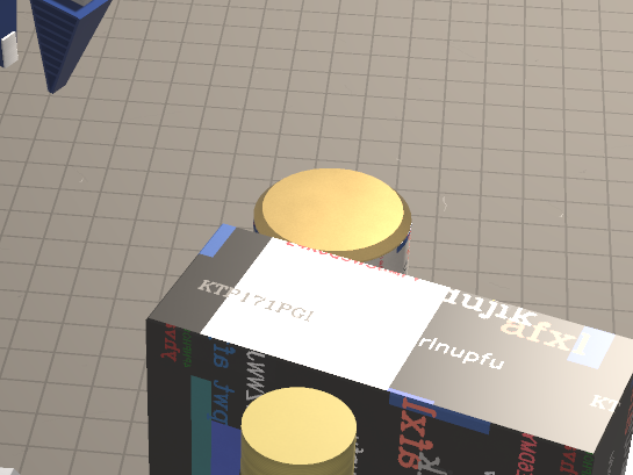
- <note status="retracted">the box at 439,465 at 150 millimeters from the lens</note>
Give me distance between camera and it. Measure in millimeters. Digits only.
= 691
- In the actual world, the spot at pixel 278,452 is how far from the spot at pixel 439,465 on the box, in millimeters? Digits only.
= 189
